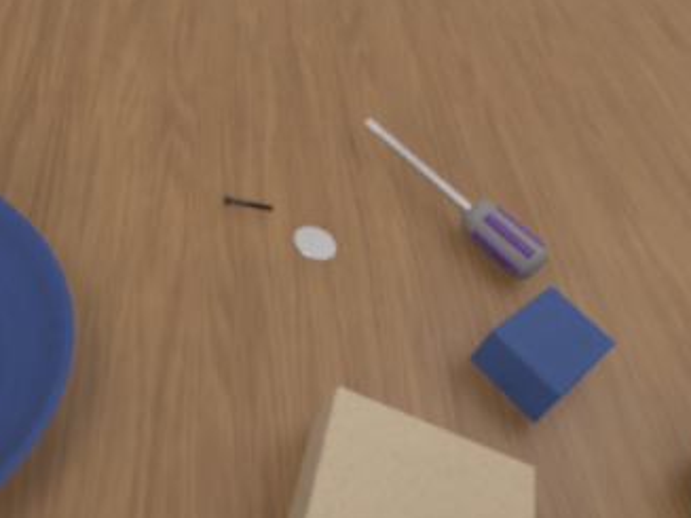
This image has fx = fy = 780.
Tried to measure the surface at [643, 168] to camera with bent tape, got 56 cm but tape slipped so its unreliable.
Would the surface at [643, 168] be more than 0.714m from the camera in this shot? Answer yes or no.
No.
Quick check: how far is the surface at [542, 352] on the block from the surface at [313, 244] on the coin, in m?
0.119m.
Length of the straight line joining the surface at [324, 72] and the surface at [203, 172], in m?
0.145m.
